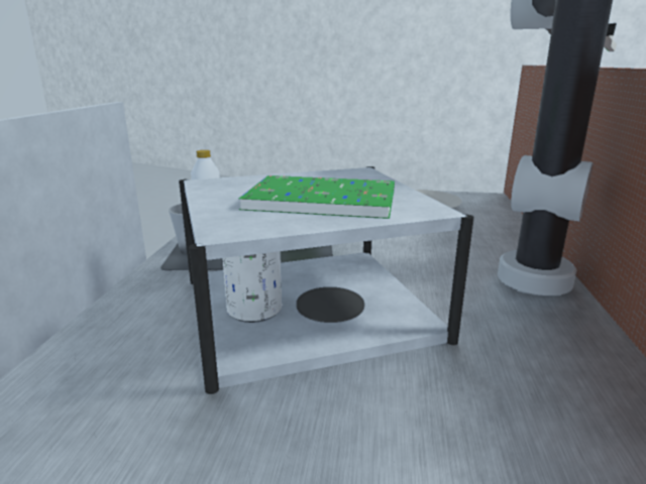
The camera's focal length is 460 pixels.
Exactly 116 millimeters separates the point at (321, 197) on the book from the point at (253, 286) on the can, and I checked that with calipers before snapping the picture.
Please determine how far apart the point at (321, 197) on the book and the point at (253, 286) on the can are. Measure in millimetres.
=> It's 116 millimeters, as stated.
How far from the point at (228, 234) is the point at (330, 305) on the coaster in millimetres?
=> It comes to 179 millimeters.
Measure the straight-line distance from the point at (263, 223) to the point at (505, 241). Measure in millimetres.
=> 485 millimeters
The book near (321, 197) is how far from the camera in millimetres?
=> Depth: 450 millimeters.
